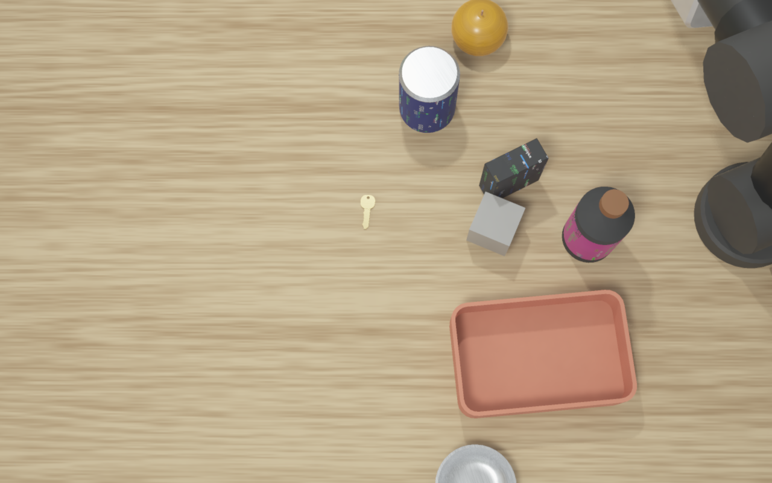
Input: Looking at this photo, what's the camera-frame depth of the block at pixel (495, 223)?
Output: Approximately 1114 mm.
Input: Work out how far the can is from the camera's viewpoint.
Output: Approximately 1098 mm.
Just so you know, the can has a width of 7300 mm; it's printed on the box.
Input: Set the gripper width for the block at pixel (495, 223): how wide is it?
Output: Approximately 51 mm.
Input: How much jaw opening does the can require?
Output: Roughly 71 mm. The 7300 mm figure must have the wrong number or unit.
